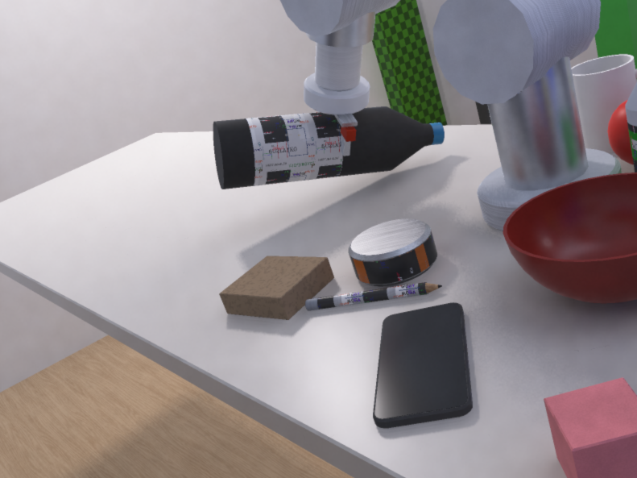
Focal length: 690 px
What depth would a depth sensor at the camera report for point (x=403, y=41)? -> 3407 millimetres.
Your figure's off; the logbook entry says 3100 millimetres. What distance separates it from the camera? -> 3100 millimetres.
